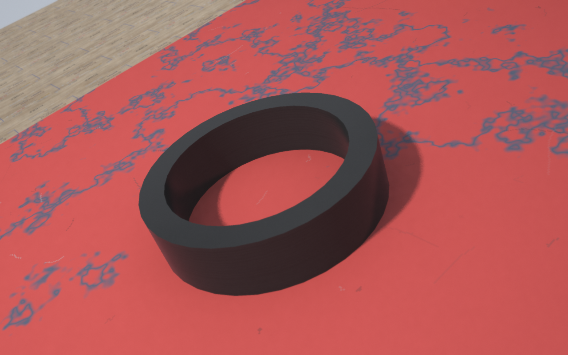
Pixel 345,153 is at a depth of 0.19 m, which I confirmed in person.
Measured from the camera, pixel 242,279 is 0.15 m away.
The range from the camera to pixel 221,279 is 0.15 m.
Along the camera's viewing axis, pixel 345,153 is 0.19 m out.
